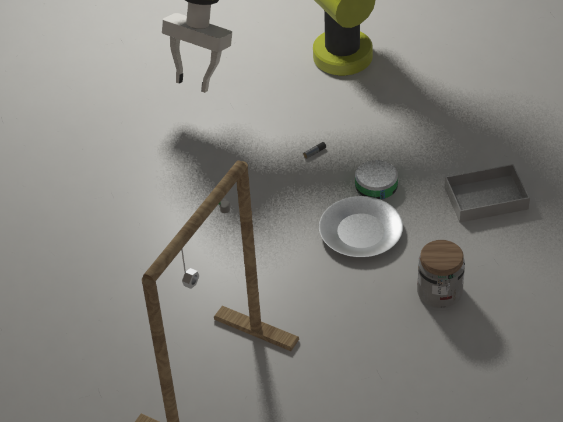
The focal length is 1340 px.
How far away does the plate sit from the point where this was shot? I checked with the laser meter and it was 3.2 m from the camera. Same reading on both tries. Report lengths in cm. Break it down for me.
Depth ≈ 320.0 cm (from the question)
Answer: 320.0 cm
